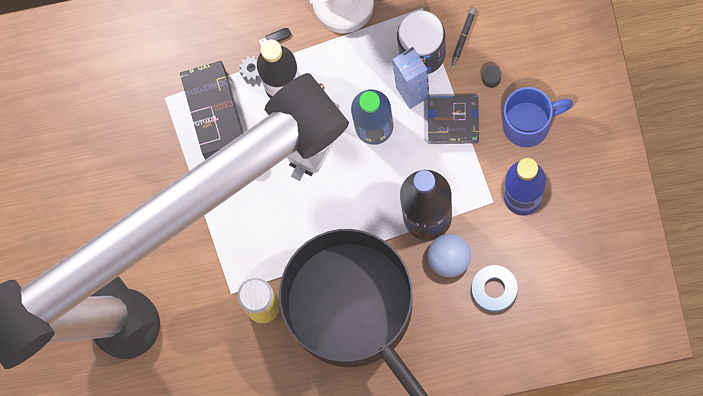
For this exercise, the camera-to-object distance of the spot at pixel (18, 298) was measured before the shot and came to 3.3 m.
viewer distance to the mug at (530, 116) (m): 3.9
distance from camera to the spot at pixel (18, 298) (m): 3.3
